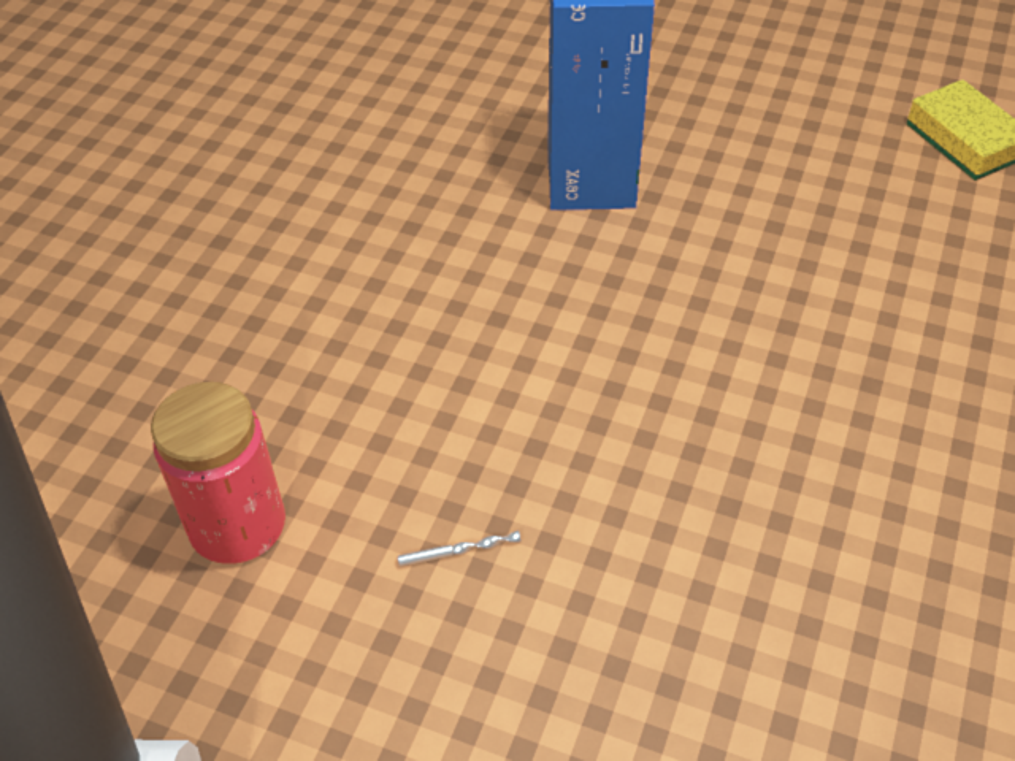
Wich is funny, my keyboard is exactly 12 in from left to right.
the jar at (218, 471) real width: 2.6 in.
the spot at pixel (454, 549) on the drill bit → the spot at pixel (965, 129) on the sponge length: 24 in.
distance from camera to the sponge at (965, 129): 42.4 in.
